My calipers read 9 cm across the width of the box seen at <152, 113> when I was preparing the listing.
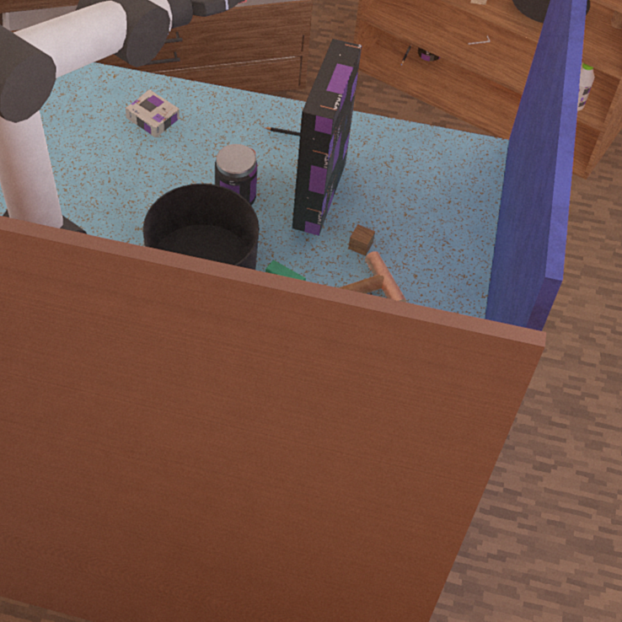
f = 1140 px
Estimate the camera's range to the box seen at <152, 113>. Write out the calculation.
Physical span = 9.0 cm (given)
Edges: (134, 101), (170, 125)
Apparent span = √((170 - 134)² + (125 - 101)²) = 43 px
Depth = focal length × physical span / apparent span = 1140 × 9.0 / 43 = 238.6 cm
